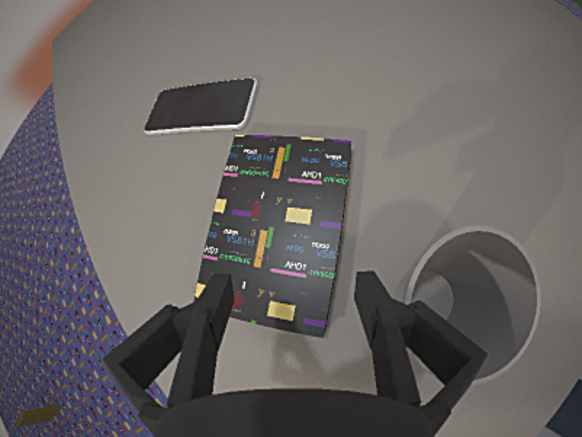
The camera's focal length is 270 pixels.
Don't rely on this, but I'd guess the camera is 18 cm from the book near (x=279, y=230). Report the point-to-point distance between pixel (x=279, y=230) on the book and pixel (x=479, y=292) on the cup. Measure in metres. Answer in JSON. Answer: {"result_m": 0.173}
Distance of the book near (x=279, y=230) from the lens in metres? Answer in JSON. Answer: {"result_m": 0.237}
